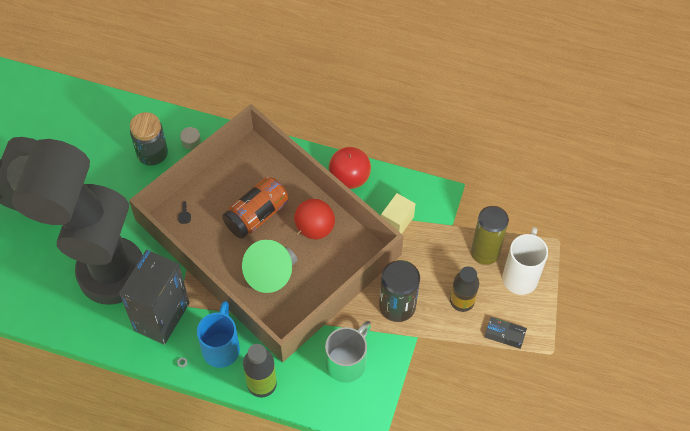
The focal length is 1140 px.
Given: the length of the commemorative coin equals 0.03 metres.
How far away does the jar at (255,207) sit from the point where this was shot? approx. 2.07 metres
